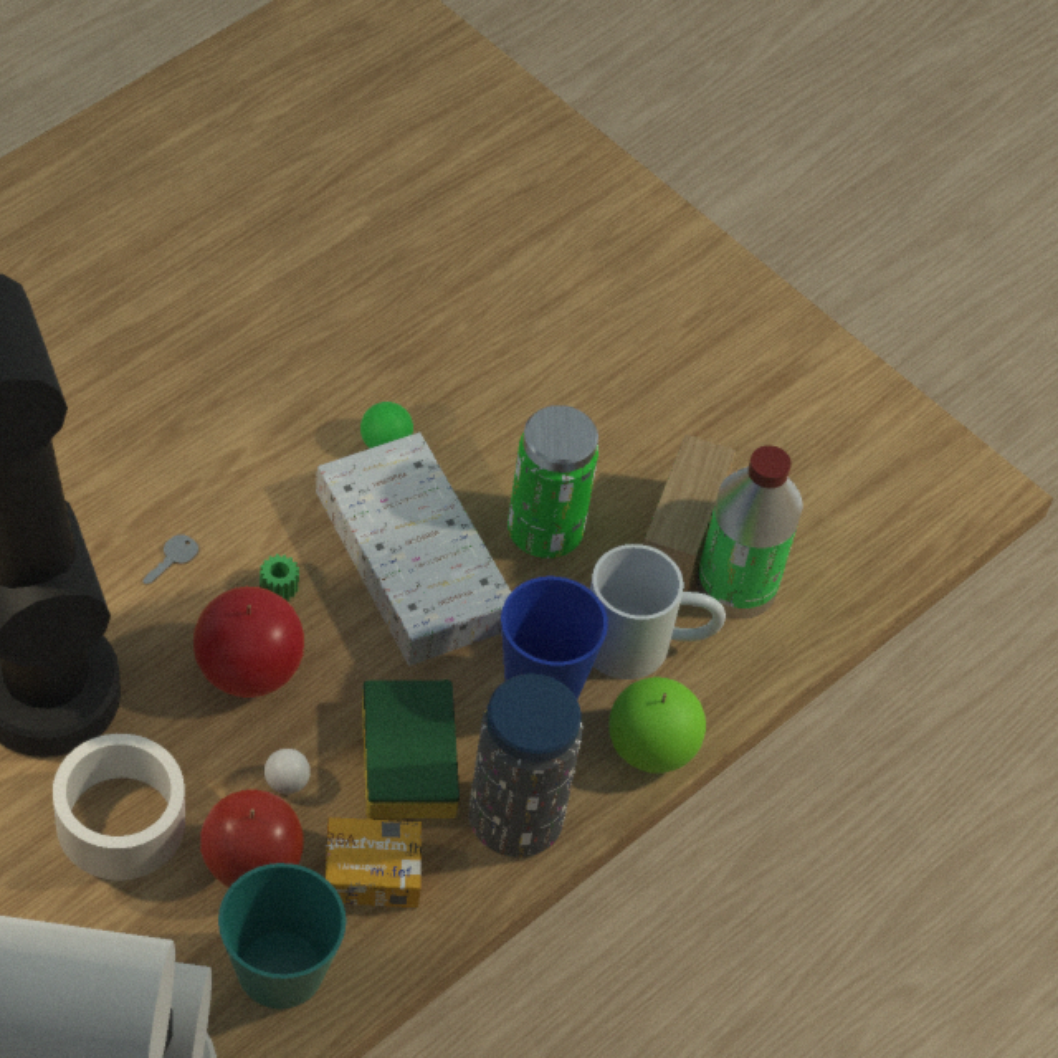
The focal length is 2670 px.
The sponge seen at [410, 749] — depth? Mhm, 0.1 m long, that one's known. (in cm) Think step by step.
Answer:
True size = 10.0 cm, as given
Edge pixels: (407, 680), (413, 817)
Size in pixels = √((413 - 407)² + (817 - 680)²) = 137 px
Depth = focal length × true size / size in pixels = 2670 × 10.0 / 137 = 194.9 cm
